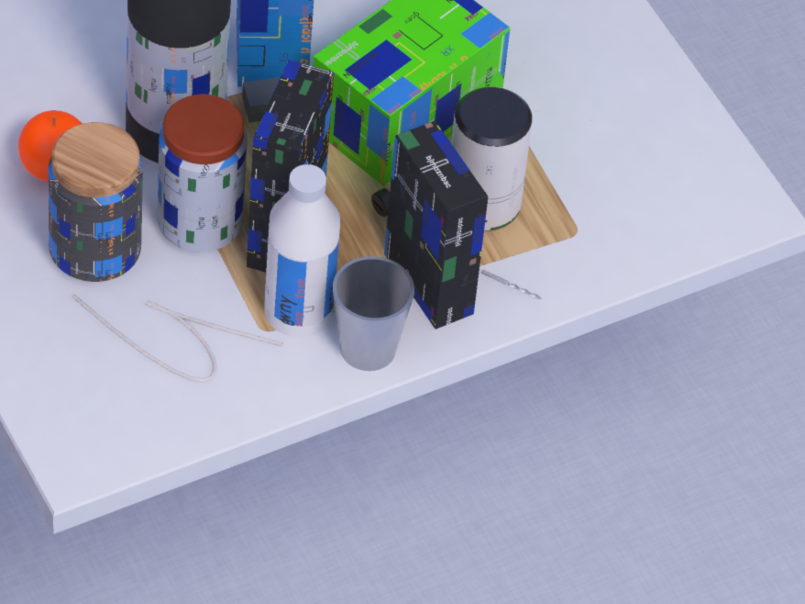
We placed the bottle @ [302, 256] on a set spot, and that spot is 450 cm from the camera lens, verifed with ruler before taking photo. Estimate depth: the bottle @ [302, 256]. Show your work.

Depth = 450.0 cm, as given
So the depth is 450.0 cm.
